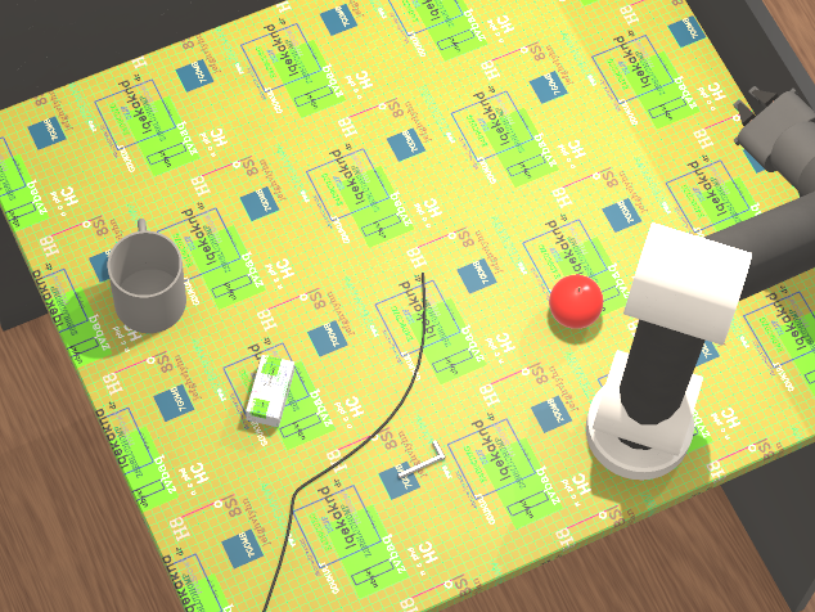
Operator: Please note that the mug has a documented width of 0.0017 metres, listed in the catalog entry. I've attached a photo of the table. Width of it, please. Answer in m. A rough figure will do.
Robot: I think there's been a mix-up: it looks like 0.1 metres, not 0.0017 metres.
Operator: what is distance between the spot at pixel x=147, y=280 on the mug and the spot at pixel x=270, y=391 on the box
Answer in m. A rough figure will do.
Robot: roughly 0.2 metres
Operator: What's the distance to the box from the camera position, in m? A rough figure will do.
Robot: roughly 2.9 metres
